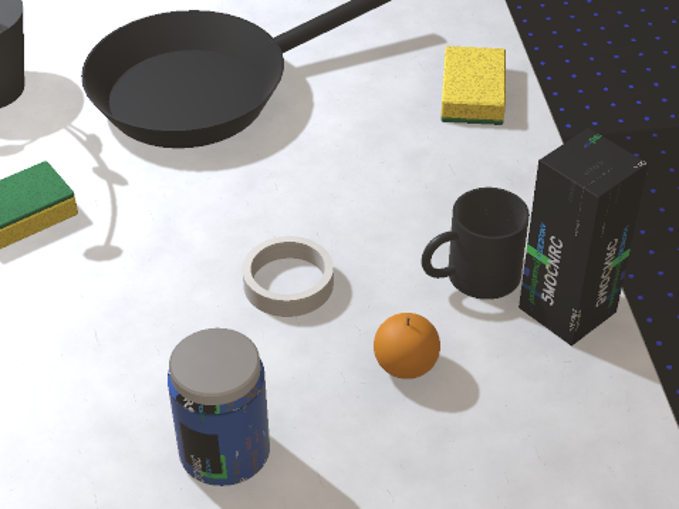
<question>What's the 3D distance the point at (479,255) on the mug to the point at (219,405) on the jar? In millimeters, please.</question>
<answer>Around 335 mm</answer>
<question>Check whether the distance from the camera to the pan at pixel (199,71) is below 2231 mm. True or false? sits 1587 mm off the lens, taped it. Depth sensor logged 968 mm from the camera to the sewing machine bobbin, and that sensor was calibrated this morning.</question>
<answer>True</answer>
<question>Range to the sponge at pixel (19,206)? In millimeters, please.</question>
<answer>Around 1367 mm</answer>
